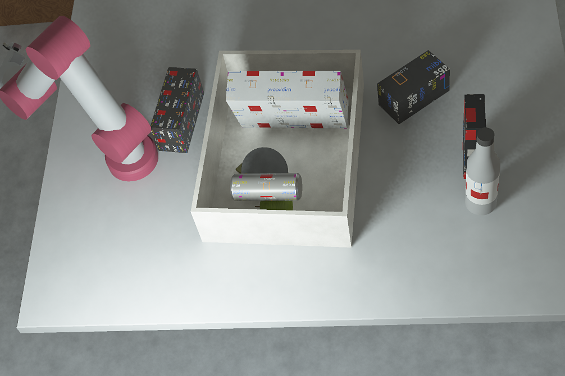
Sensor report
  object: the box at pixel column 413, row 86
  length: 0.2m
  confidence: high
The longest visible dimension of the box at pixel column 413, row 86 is 0.2m.
